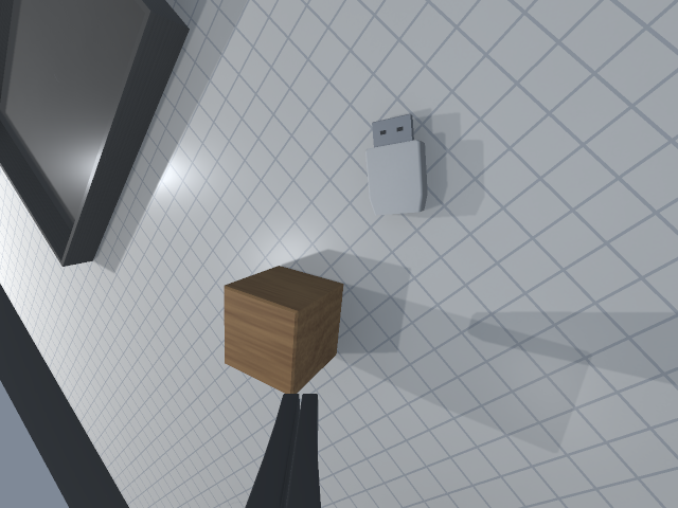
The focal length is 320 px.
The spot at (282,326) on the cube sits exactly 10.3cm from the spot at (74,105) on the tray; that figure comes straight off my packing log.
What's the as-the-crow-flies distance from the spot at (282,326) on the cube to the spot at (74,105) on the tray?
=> I'll go with the given 10.3cm.
